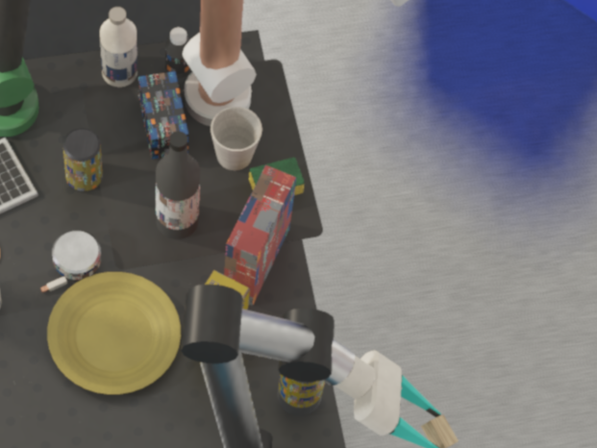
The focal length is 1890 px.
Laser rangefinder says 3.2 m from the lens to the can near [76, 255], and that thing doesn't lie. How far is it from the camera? 3.2 m
